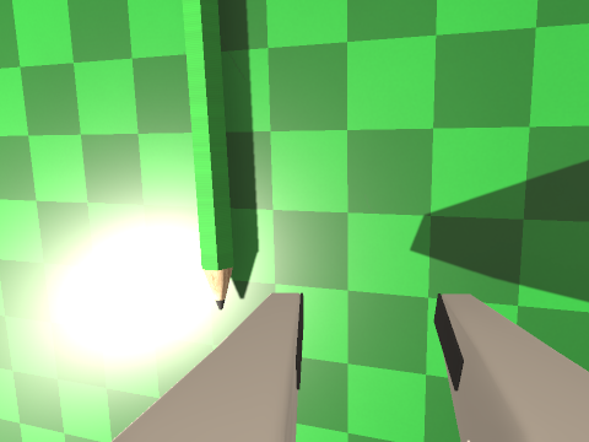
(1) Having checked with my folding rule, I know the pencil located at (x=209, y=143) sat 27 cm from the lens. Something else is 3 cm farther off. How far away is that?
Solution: 30 cm
